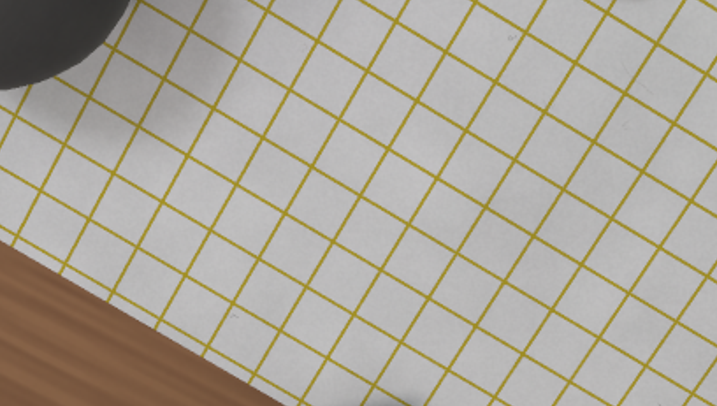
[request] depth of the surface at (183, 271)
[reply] 28.3 cm
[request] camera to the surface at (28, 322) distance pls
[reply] 29.3 cm
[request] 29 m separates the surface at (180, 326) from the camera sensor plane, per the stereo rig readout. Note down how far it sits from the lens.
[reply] 29 m can't be right. It looks like about 28.6 cm.
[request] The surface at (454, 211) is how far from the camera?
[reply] 27 cm
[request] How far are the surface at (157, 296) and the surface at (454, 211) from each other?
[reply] 6.8 cm
